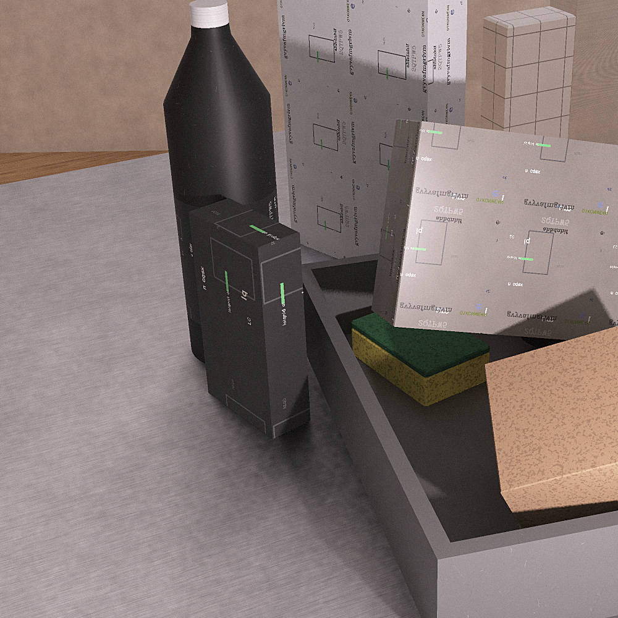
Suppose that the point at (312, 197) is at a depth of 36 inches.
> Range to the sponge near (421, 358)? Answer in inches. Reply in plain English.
Depth: 28.4 inches.
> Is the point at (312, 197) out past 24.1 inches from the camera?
Yes
